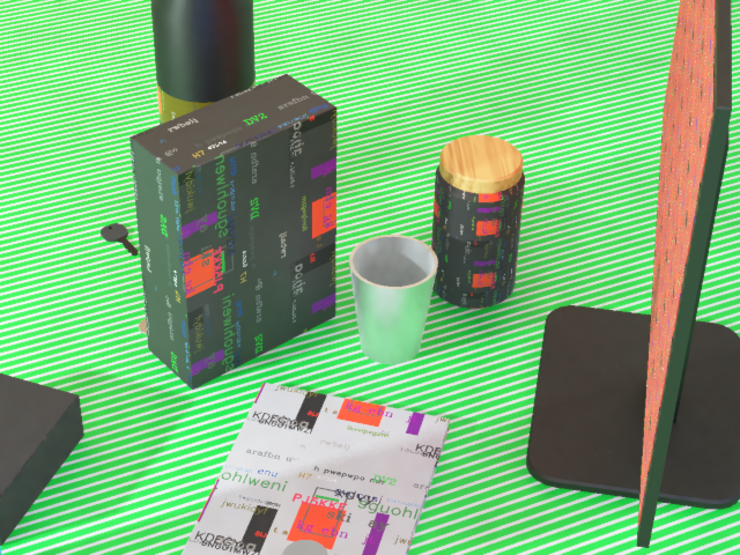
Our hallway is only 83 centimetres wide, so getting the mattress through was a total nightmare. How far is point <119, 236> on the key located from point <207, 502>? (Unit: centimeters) 36.1 centimetres
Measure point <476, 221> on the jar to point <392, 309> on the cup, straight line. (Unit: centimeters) 11.1 centimetres
